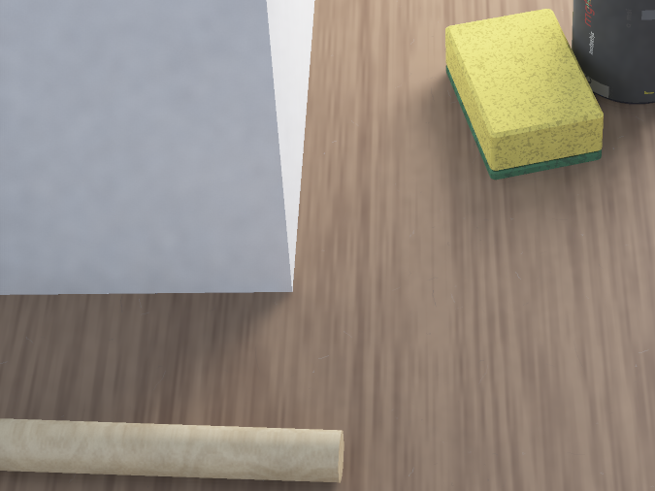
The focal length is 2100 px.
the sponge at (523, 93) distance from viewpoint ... 115.8 cm
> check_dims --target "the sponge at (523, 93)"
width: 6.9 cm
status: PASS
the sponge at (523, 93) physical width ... 6.9 cm
